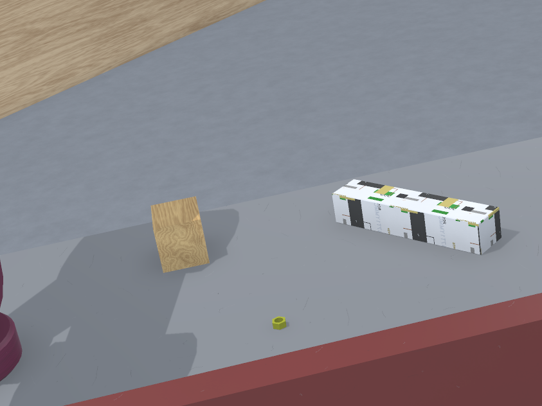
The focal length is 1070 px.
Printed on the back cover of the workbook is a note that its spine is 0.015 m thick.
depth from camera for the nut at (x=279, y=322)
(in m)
1.033 m.
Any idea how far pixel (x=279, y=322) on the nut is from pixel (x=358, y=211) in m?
0.213 m.
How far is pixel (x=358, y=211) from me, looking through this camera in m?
1.195 m.
